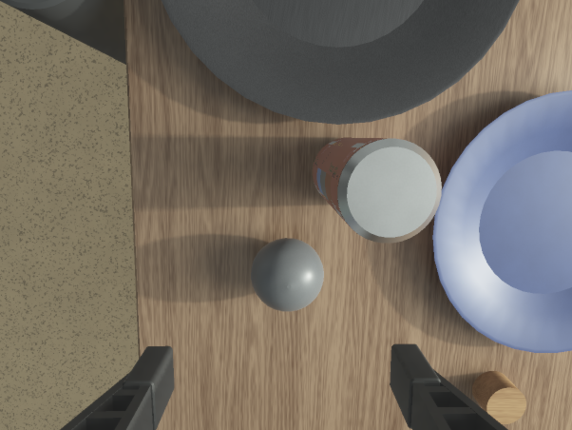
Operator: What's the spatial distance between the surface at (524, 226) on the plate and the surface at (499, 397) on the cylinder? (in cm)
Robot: 14.2 centimeters
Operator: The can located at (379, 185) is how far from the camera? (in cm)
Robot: 21.3 centimeters
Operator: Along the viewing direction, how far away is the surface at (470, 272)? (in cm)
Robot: 35.4 centimeters
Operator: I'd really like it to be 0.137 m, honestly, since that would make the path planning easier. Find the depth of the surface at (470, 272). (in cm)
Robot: 35.4 centimeters
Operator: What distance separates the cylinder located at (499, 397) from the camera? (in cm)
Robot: 35.8 centimeters
